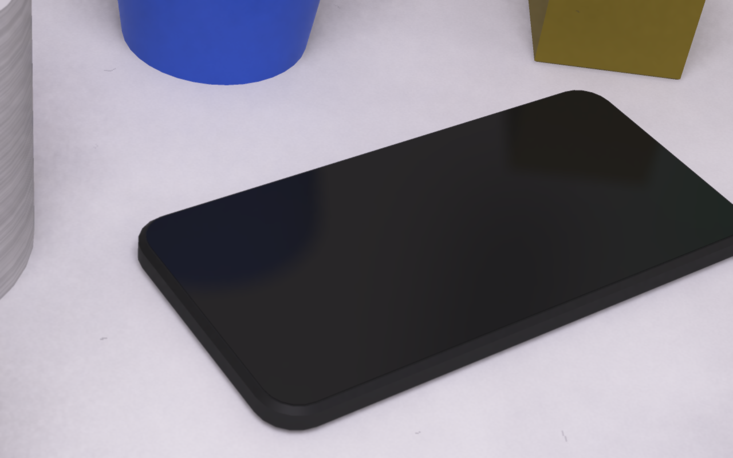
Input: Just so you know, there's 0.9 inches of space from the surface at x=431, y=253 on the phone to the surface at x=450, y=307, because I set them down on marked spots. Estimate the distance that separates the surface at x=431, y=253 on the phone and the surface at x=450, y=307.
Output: 0.9 inches.
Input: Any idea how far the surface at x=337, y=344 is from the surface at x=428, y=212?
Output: 2.6 inches.
